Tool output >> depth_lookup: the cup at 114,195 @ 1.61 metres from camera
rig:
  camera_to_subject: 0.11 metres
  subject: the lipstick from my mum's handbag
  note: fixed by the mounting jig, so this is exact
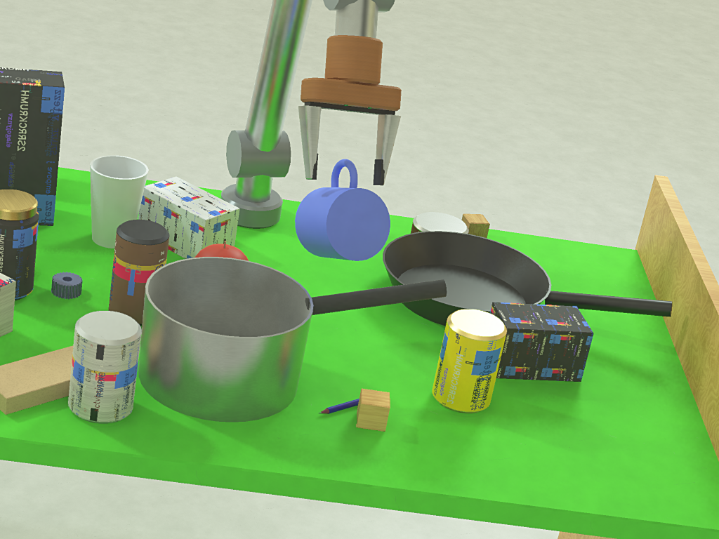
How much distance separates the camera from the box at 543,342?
1.52 metres.
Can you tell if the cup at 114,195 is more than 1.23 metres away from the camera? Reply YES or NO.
YES.
